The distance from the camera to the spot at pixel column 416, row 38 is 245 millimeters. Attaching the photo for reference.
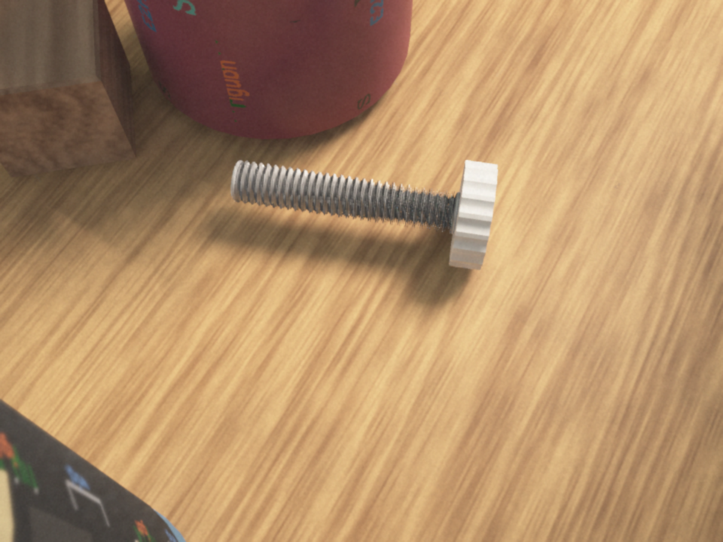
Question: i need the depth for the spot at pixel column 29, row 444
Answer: 91 millimeters

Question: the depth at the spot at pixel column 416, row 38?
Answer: 245 millimeters

